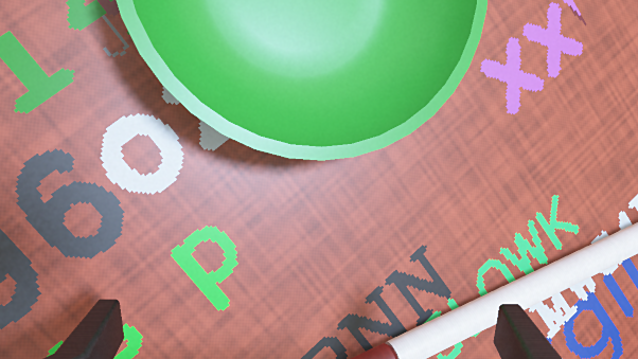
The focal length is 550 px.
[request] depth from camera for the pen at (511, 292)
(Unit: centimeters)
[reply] 15.6 cm.
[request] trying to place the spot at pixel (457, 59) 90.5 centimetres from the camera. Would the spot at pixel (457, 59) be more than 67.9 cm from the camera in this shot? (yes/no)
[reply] No.
